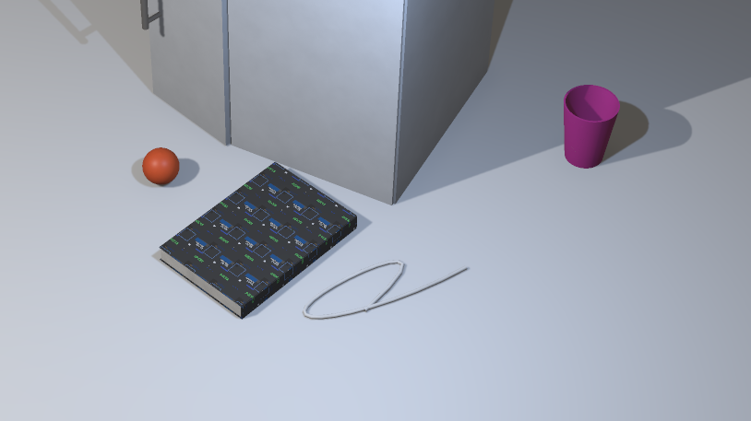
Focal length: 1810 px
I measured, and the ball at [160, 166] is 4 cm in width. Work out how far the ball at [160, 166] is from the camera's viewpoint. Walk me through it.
Physical size ≈ 4.0 cm (as stated)
Edges: (148, 179), (174, 153)
Size in pixels = √((174 - 148)² + (179 - 153)²) = 37 px
Depth = focal length × physical size / size in pixels = 1810 × 4.0 / 37 = 195.7 cm
